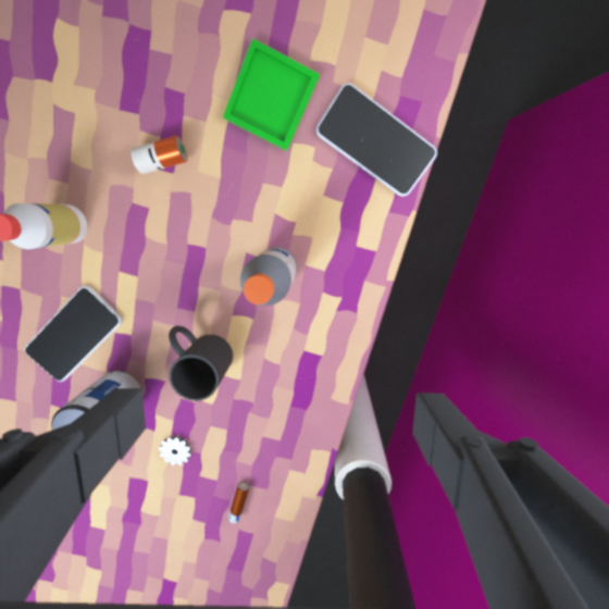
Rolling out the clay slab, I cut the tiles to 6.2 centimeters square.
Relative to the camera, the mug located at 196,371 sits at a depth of 54.7 centimeters.
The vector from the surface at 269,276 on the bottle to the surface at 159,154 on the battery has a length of 22.9 centimeters.
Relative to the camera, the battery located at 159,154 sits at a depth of 45.3 centimeters.
